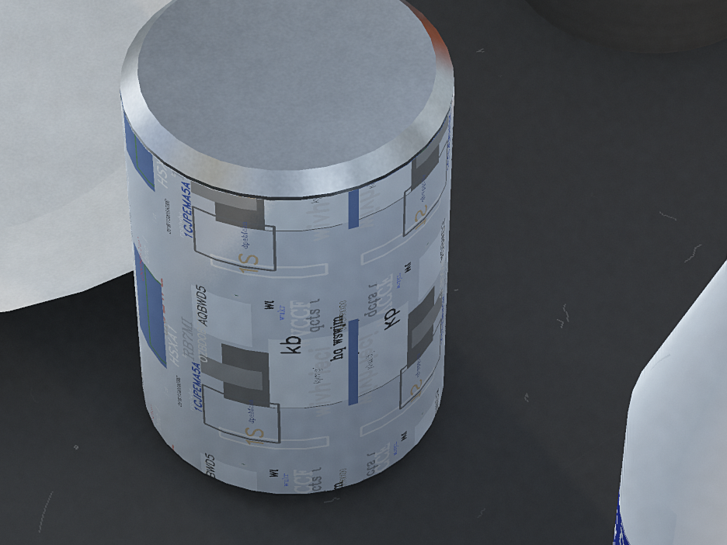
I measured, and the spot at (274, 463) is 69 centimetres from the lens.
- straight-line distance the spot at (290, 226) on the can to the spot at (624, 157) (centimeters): 18
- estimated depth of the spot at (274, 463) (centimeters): 69
